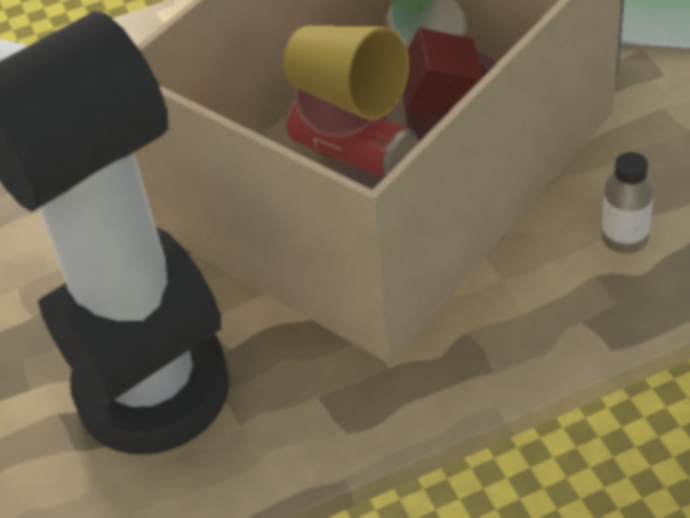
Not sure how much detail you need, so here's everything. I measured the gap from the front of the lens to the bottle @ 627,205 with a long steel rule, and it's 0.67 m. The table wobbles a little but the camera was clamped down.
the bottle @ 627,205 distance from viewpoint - 0.67 m
